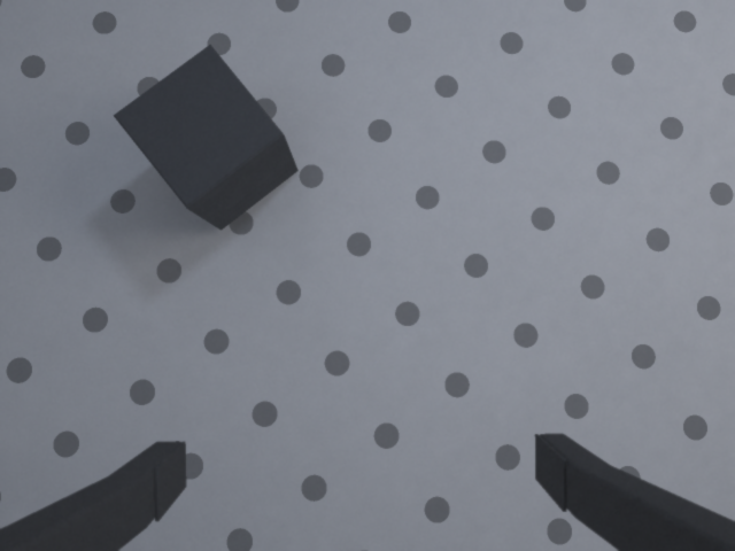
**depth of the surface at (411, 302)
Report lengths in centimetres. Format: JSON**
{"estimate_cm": 23.5}

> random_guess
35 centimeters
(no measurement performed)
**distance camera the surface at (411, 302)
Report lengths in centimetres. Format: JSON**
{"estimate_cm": 23.5}

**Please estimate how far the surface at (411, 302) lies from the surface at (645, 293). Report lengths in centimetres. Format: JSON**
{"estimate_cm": 12.1}

